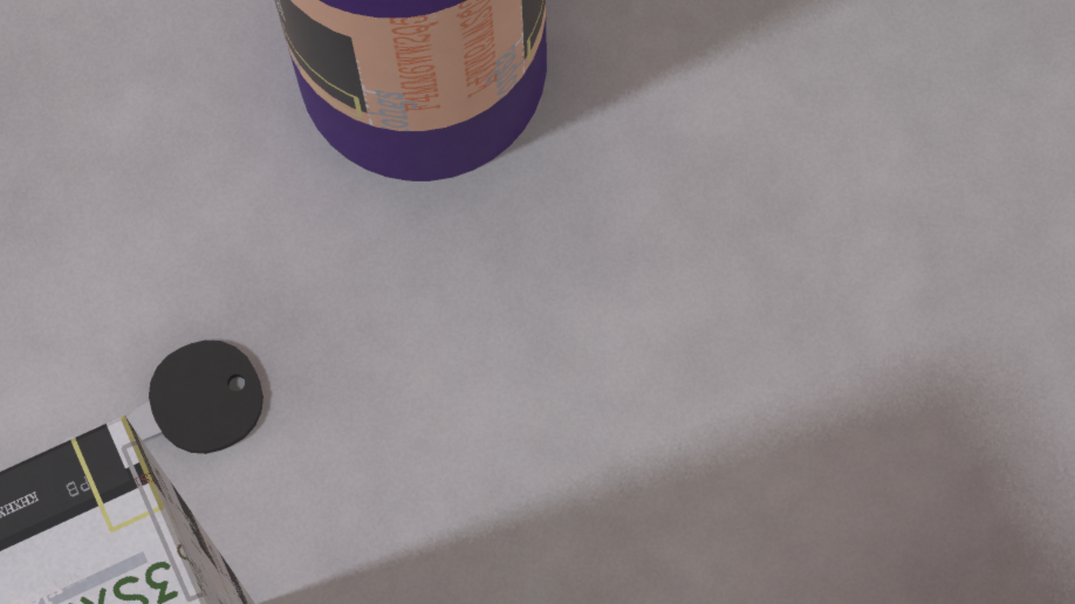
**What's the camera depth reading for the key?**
approximately 67.9 centimeters

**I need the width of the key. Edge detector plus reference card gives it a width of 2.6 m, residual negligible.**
Roughly 2.6 centimeters. The 2.6 m figure must have the wrong number or unit.

